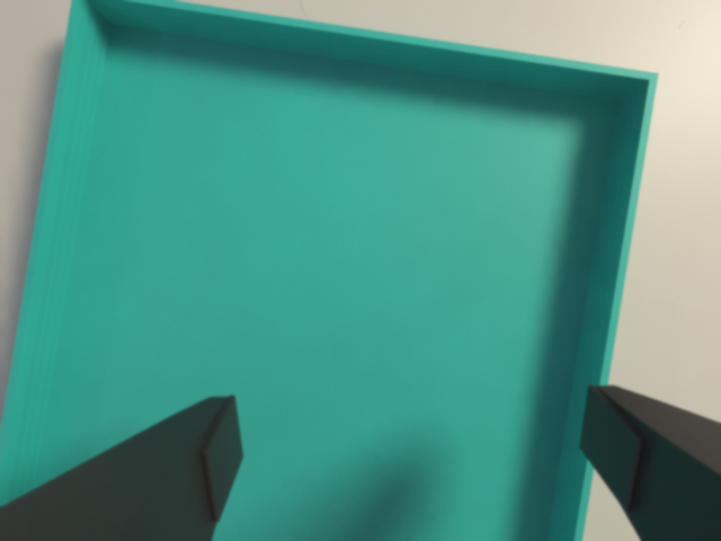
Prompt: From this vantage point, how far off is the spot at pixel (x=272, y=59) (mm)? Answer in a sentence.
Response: It's about 141 mm away.

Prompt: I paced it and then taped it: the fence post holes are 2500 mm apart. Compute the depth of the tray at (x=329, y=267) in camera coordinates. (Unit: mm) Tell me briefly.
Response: Estimated at 140 mm.

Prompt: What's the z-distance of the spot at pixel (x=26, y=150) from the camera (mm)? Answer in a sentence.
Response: I'd say 146 mm.

